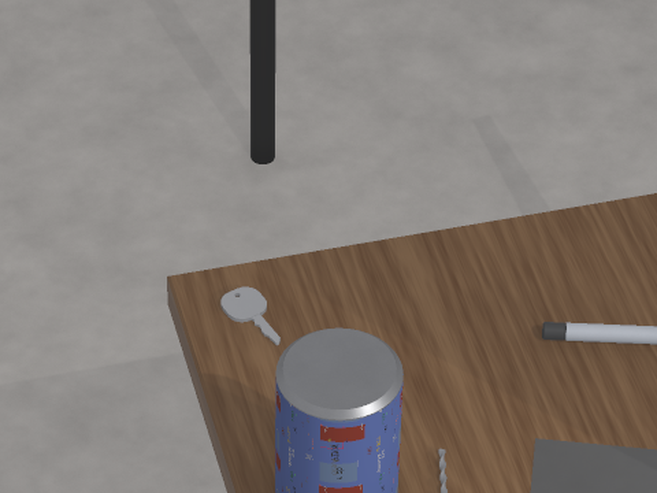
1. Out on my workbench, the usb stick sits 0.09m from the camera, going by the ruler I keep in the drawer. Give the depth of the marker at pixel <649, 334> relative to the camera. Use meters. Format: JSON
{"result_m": 1.77}
